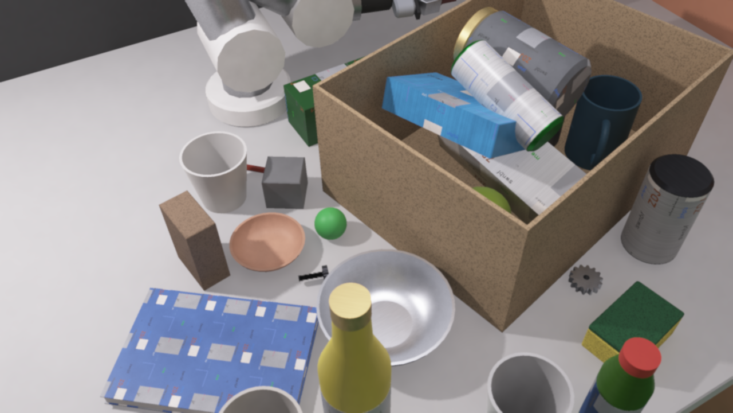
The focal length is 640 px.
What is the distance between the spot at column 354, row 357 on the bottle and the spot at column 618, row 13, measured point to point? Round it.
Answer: 61 cm
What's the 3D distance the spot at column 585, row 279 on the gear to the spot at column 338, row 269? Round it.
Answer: 28 cm
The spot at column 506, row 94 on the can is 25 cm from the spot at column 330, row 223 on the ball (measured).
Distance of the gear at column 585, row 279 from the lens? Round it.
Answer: 73 cm
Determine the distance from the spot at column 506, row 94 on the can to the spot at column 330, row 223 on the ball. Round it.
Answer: 25 cm
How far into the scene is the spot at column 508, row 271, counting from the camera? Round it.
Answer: 63 cm
